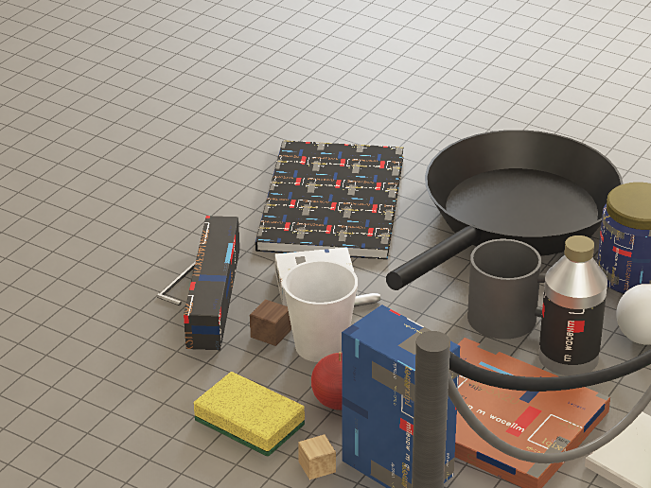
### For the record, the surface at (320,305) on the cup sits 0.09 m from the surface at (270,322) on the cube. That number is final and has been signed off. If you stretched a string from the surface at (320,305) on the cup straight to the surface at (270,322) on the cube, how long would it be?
0.09 m

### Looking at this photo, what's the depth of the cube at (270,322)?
1.87 m

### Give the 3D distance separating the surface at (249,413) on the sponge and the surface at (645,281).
0.5 m

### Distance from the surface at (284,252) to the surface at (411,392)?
0.47 m

